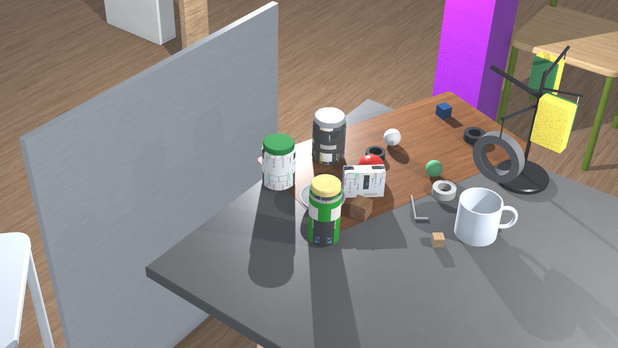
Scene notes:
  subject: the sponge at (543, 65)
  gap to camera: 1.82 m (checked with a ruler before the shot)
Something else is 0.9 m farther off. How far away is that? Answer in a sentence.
It works out to 2.72 m.
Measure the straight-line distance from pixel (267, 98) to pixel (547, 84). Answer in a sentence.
As the crow flies, pixel (267, 98) to pixel (547, 84) is 0.86 m.
